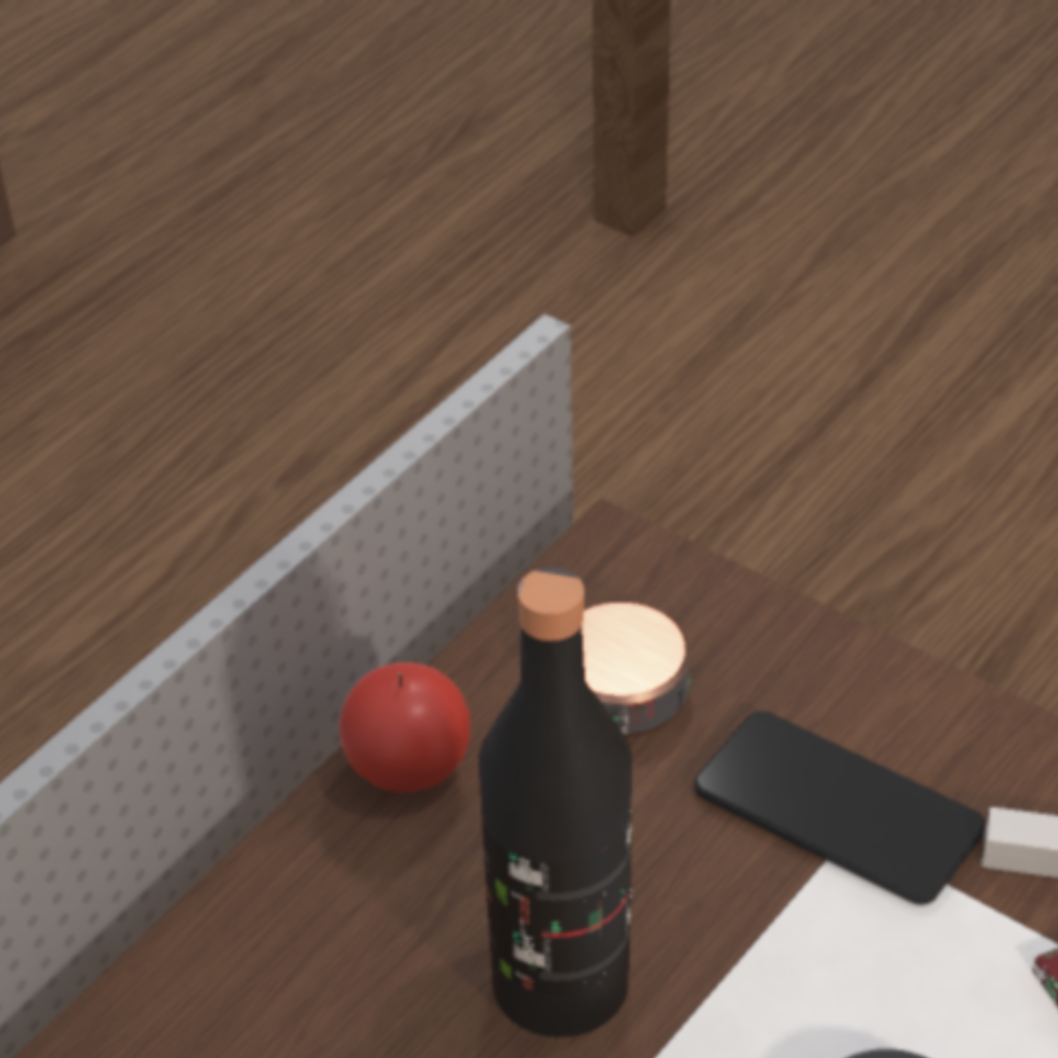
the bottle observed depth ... 1123 millimeters
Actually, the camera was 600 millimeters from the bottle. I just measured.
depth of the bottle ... 600 millimeters
